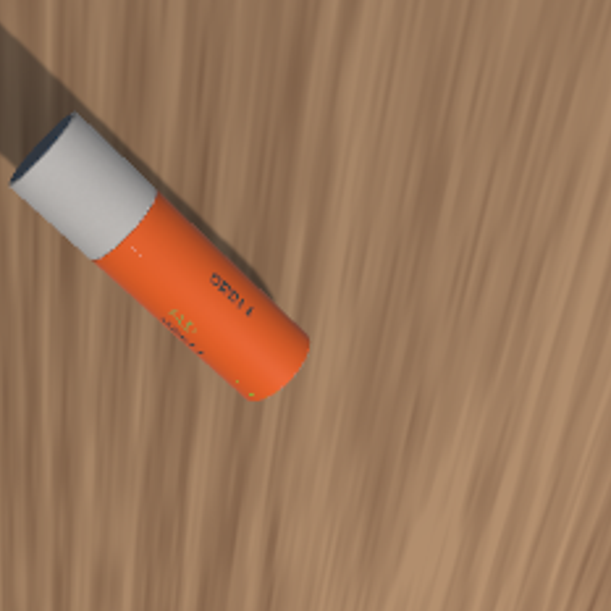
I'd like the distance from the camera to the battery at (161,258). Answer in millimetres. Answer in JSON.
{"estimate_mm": 166}
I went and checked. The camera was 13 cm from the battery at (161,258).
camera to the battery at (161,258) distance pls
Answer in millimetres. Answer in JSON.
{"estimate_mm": 130}
